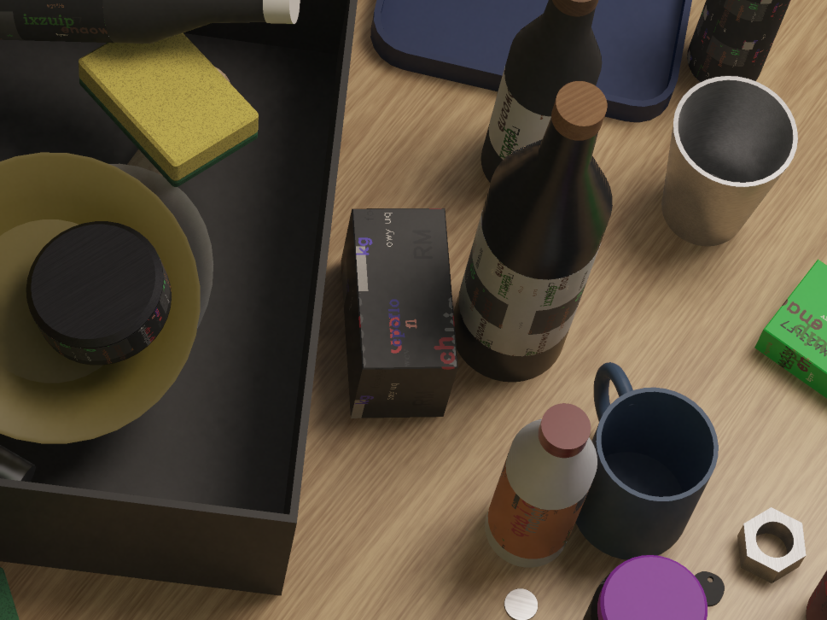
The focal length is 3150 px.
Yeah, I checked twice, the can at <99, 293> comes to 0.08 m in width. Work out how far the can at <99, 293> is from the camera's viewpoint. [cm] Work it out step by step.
Real span = 8.0 cm (as stated)
Opposite edges: (37, 324), (160, 262)
Span in the image = √((160 - 37)² + (324 - 262)²) = 138 px
Distance = focal length × real span / span in the image = 3150 × 8.0 / 138 = 182.6 cm
